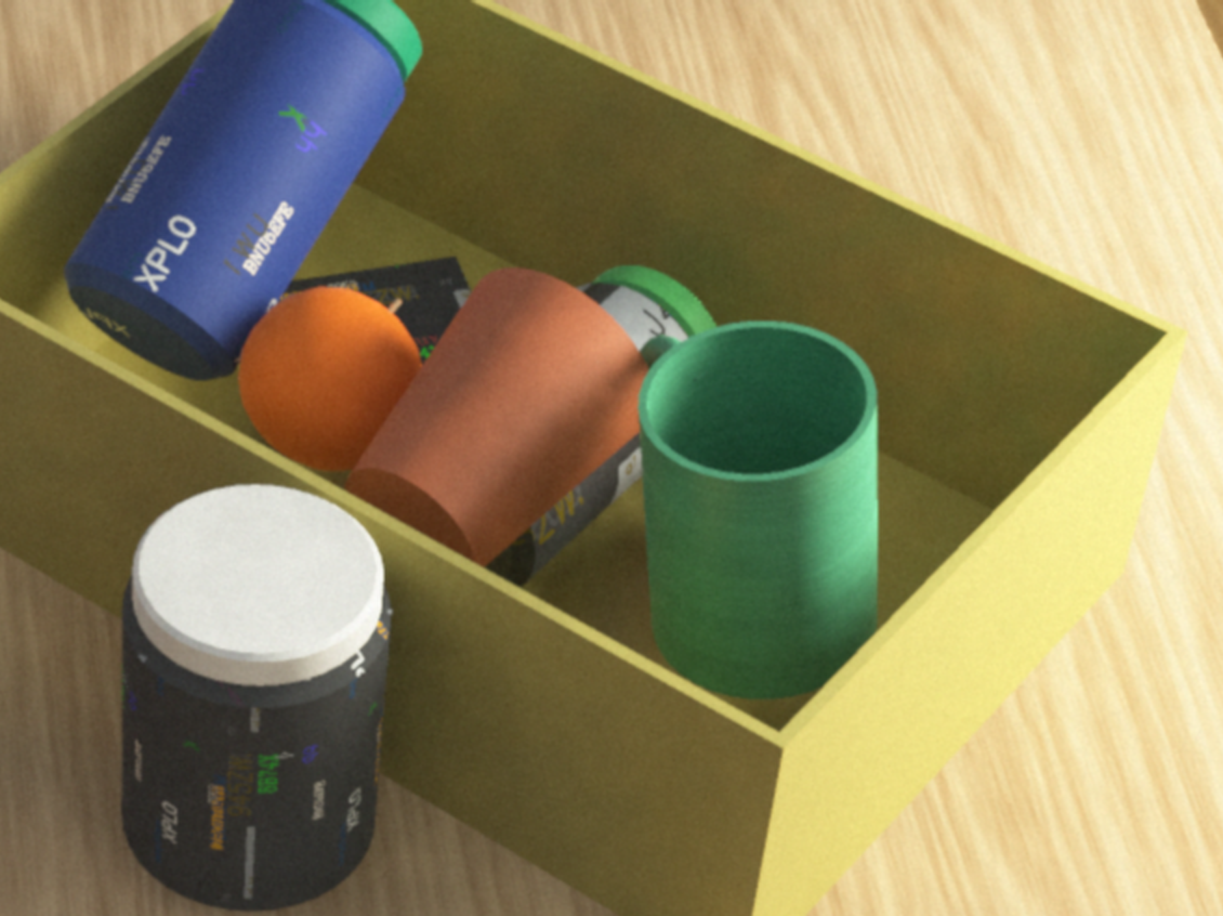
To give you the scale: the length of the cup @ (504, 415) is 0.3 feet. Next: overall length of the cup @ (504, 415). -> 0.3 feet.
